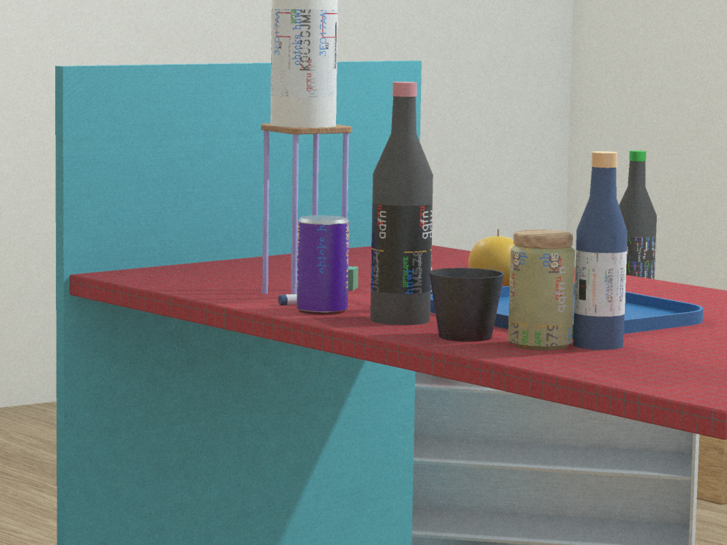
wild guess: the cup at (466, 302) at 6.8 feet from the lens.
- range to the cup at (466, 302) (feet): 8.1
